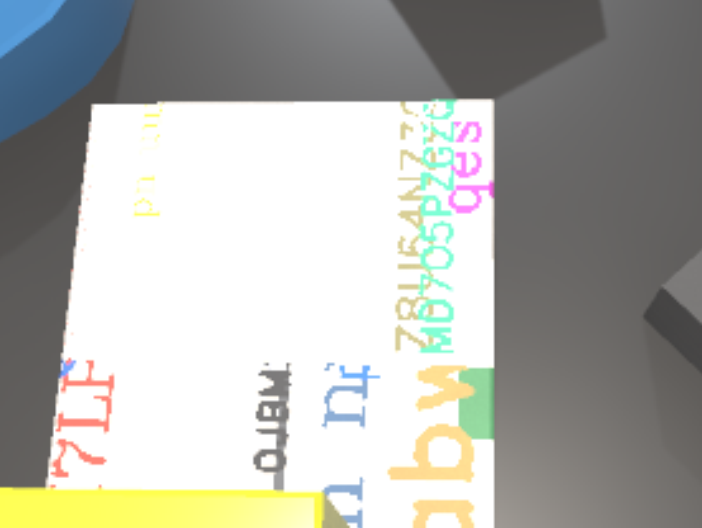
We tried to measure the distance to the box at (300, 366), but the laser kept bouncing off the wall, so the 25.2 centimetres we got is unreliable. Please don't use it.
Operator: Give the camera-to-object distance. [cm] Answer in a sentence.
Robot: Measured from the camera, the box at (300, 366) is 21.1 centimetres away.
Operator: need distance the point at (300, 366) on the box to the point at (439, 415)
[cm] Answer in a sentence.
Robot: The 3D distance between the point at (300, 366) on the box and the point at (439, 415) comes to 2.9 centimetres.
